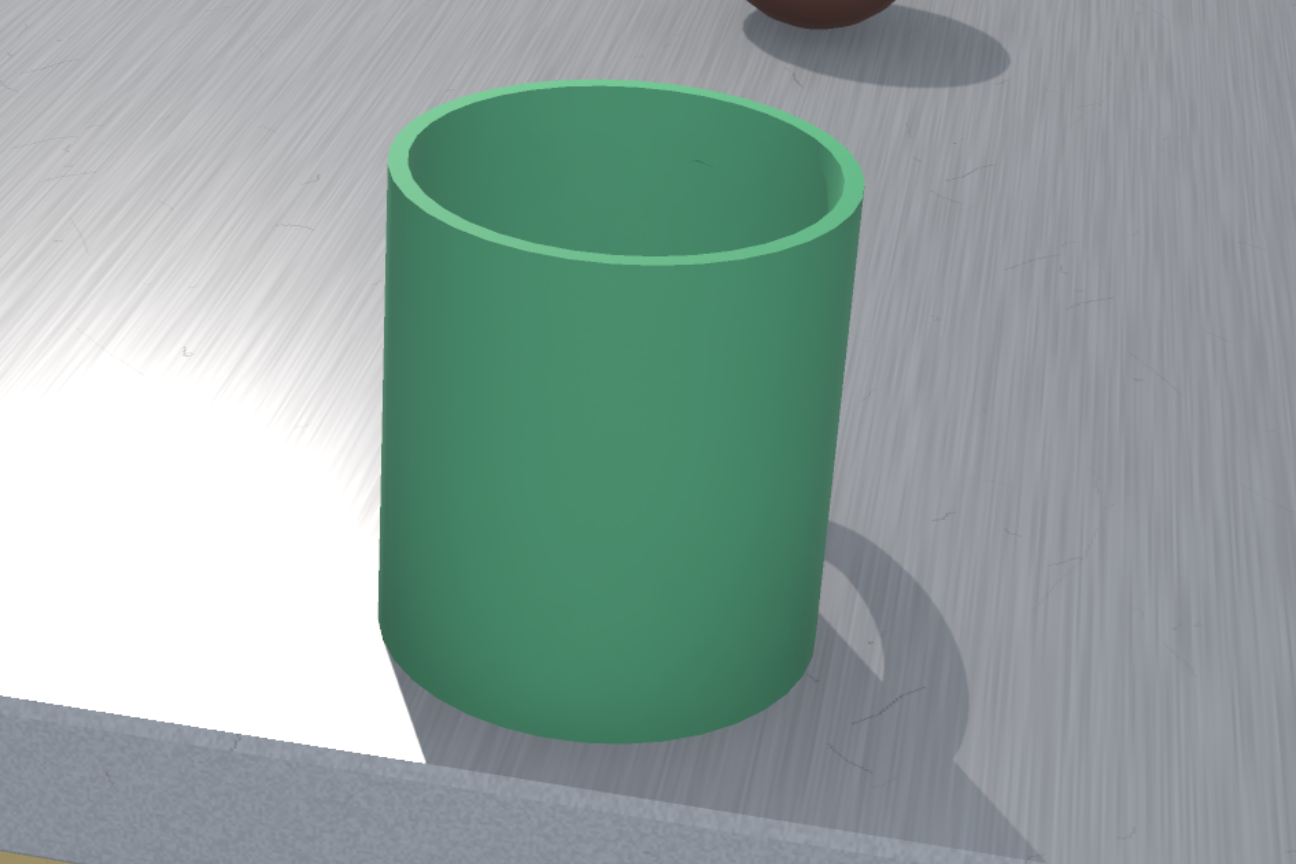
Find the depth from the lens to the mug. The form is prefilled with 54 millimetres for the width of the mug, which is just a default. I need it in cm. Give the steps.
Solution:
Physical size ≈ 6.9 cm
Edge pixels: (383, 387), (837, 435)
Size in the image = √((837 - 383)² + (435 - 387)²) = 457 px
Focal length ≈ 2670 px
Depth = focal length · physical size / size in the image = 2670 · 6.9 / 457 = 40.3 cm
